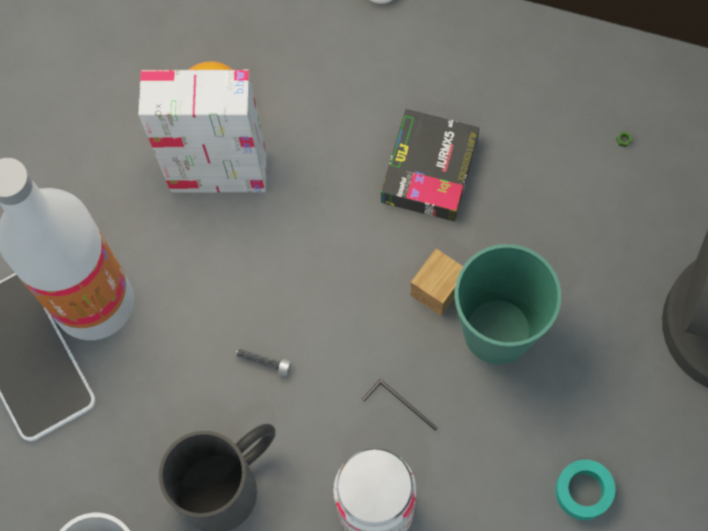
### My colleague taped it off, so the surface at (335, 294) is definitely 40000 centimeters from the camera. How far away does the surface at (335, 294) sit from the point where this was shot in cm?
That 40000 centimeters doesn't fit this picture. I'd estimate 126.6 centimeters.

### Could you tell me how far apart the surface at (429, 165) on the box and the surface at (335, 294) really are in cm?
about 15 centimeters

